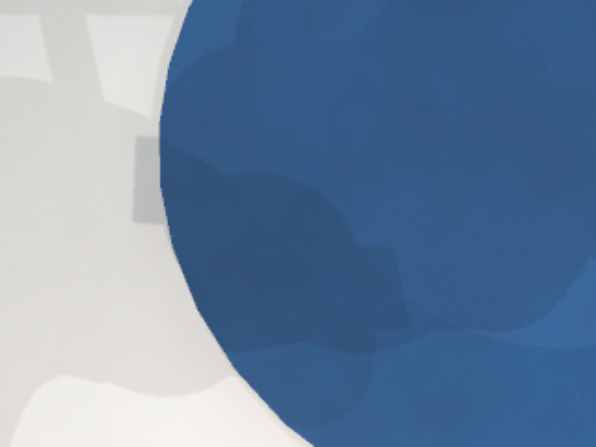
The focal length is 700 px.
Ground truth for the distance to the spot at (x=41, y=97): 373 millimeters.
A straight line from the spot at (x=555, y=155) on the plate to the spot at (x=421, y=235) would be 68 millimeters long.
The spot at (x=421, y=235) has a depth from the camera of 309 millimeters.
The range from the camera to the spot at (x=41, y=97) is 373 millimeters.
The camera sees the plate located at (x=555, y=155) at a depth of 309 millimeters.
